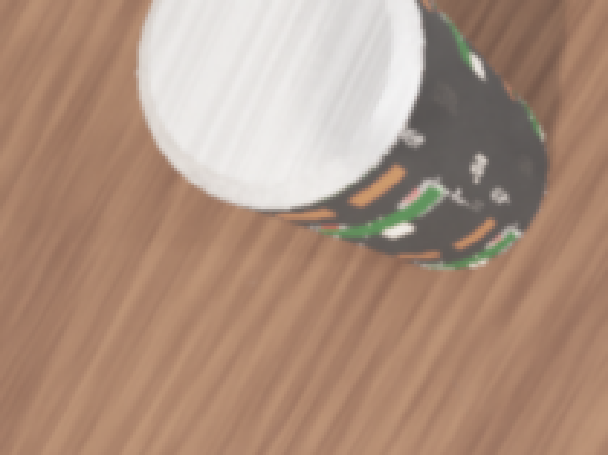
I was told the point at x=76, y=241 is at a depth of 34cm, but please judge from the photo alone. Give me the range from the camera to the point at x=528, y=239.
About 34.9cm
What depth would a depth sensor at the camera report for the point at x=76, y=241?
About 39.5cm
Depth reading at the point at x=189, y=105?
About 23.7cm
